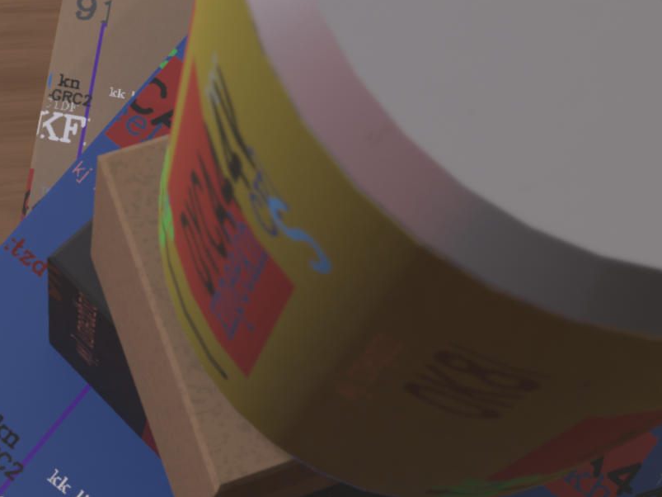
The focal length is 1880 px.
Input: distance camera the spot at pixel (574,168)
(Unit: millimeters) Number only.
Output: 141
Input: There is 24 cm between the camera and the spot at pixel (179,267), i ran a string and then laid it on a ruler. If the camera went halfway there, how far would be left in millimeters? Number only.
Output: 120
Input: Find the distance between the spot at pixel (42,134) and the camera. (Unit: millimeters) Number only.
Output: 428
